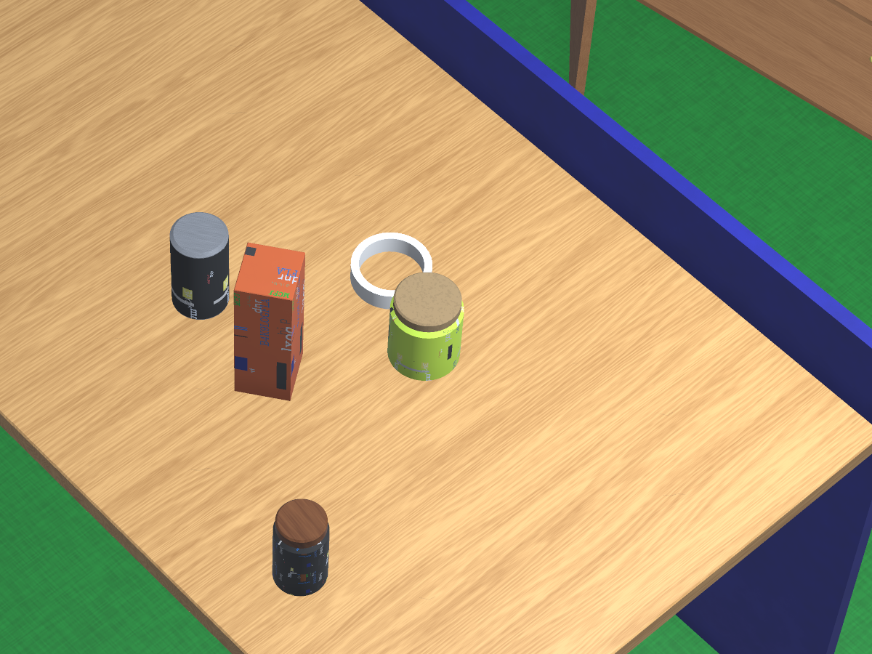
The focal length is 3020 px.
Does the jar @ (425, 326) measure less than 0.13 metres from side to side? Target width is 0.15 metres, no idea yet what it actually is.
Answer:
yes
